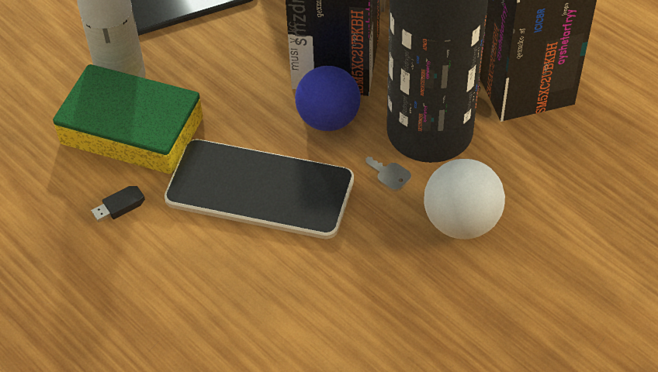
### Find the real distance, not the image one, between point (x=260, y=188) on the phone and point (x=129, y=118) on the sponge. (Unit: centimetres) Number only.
12.9

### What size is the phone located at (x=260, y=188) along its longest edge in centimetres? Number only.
15

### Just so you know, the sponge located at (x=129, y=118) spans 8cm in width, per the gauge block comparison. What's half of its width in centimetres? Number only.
4

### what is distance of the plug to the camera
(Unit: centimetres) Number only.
105.7

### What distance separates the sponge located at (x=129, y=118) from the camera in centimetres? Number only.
108.2

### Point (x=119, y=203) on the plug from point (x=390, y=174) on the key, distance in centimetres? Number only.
24

